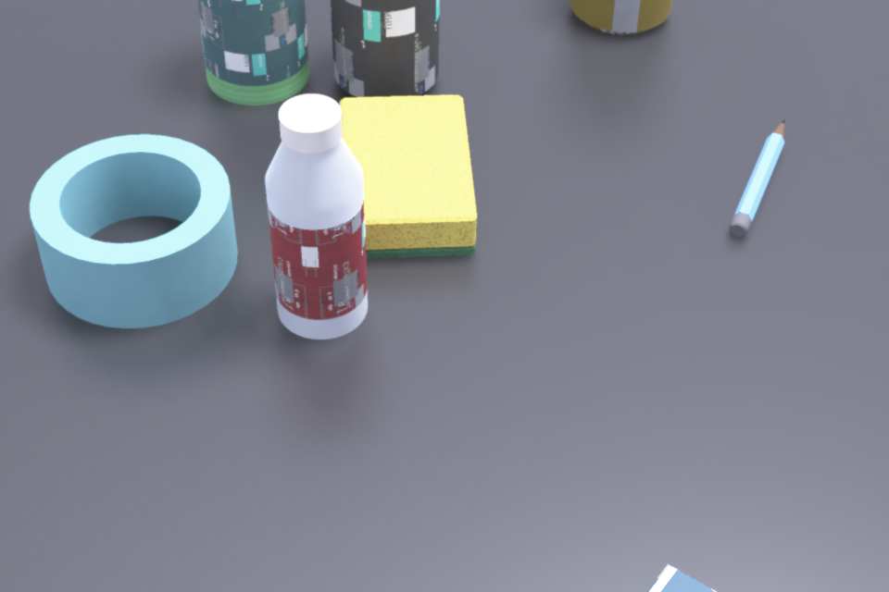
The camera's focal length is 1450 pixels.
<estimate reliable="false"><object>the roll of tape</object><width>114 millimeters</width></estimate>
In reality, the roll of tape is 103 millimeters wide.
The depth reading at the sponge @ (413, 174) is 832 millimeters.
